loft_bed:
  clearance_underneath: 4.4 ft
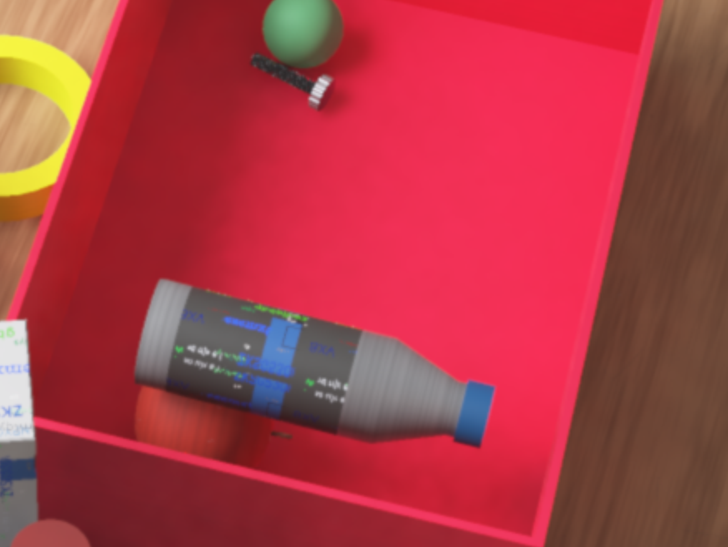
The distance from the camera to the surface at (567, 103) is 5.3 ft.
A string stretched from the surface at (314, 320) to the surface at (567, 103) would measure 0.9 ft.
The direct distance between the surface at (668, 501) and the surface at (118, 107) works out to 1.1 ft.
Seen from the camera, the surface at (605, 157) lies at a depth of 5.2 ft.
